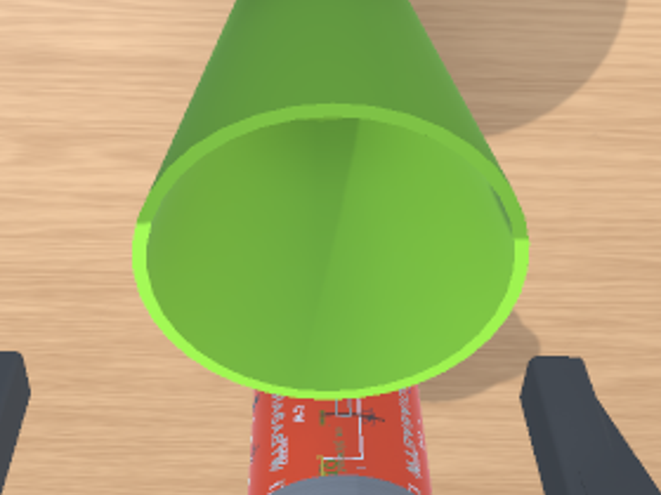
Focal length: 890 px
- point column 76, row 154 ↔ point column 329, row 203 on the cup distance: 93 millimeters
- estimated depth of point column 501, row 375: 370 millimeters
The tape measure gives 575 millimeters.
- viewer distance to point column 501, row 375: 575 millimeters
